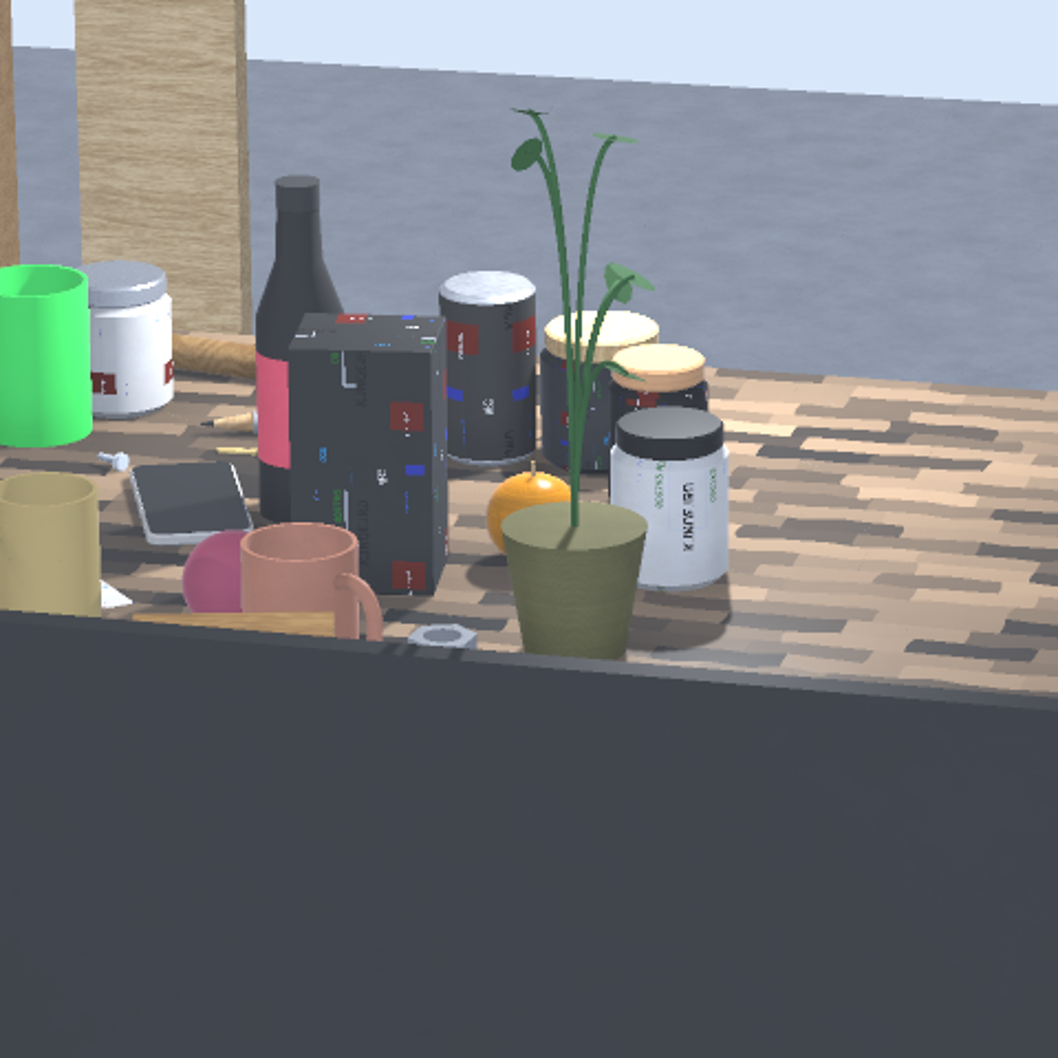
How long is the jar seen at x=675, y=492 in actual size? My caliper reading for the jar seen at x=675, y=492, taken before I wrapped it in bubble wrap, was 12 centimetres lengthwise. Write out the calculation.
Real size ~ 12.0 cm, as given
So the length is 12.0 cm.
